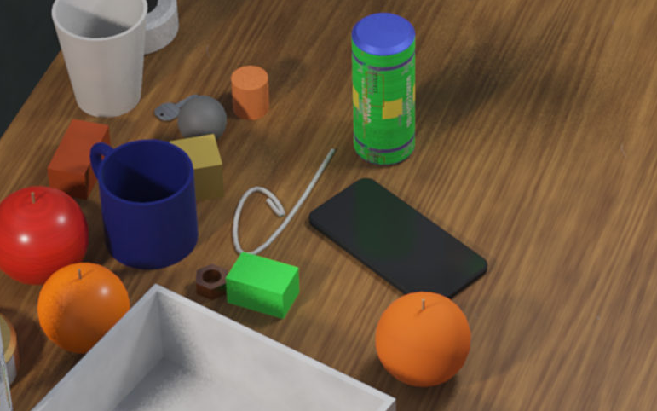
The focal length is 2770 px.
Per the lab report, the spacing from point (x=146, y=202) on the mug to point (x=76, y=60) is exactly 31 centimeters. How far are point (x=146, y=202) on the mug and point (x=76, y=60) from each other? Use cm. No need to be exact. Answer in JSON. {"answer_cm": 31}
